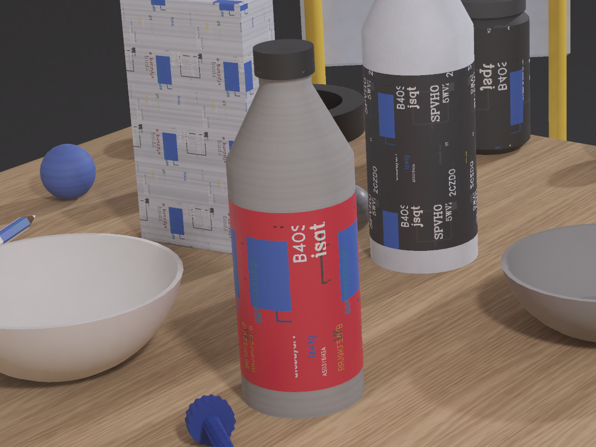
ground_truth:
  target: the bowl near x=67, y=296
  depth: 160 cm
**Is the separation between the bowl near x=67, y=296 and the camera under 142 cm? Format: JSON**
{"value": false}

